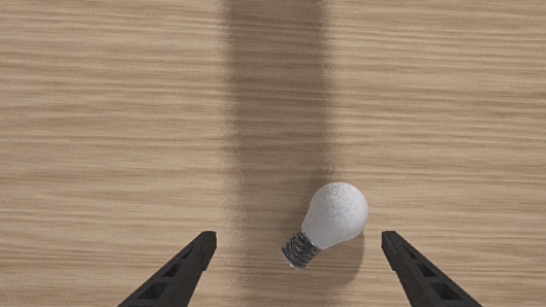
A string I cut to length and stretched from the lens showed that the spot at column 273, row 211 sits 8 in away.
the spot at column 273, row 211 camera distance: 8 in.
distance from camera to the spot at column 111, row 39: 8 in.
